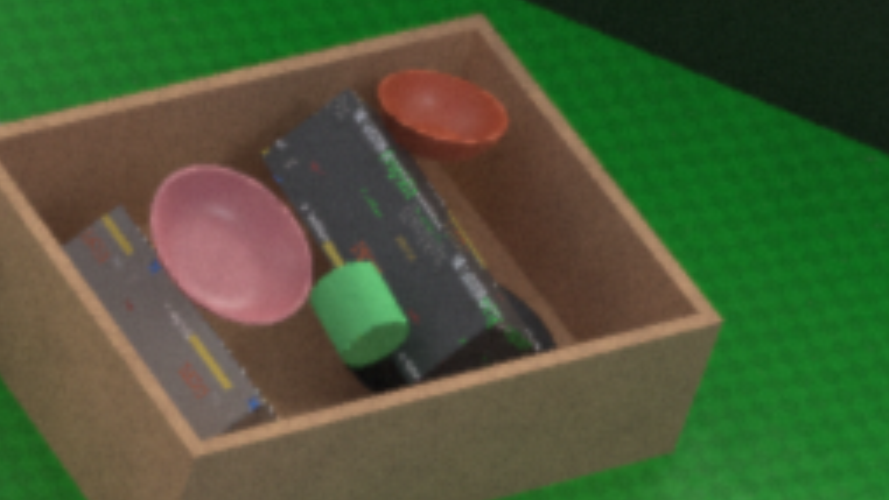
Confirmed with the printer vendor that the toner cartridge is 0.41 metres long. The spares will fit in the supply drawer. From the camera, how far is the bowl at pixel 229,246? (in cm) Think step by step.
Actual span ≈ 11.6 cm
Edge pixels: (165, 180), (294, 309)
Span in pixels = √((294 − 165)² + (309 − 180)²) = 182 px
Focal length ≈ 8060 px
Depth = focal length × actual span ÷ span in pixels = 8060 × 11.6 ÷ 182 = 513.7 cm
